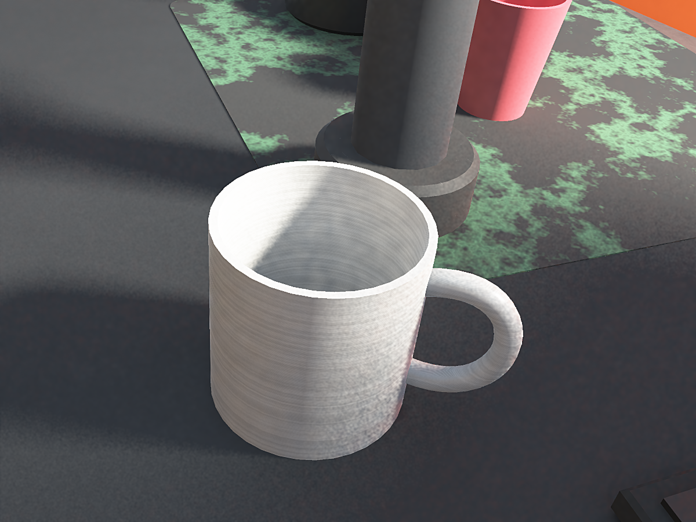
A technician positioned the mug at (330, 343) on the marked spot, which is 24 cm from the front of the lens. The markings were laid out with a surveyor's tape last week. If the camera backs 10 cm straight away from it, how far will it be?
34 cm
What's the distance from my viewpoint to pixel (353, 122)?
37.9 cm
